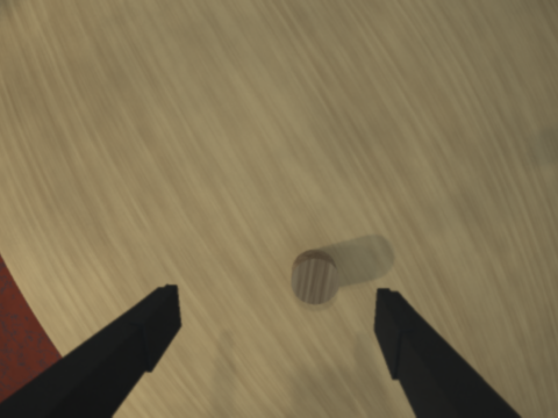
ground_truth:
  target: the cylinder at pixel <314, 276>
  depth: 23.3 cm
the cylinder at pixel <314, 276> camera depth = 23.3 cm
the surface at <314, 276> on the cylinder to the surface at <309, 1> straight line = 18 cm
